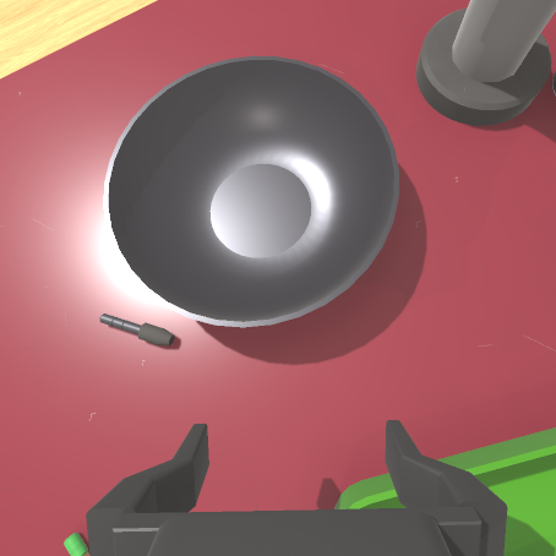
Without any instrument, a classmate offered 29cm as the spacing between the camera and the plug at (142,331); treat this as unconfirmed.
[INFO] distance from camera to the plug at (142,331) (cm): 26
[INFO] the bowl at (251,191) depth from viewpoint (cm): 28
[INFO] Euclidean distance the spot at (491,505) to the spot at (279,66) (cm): 26
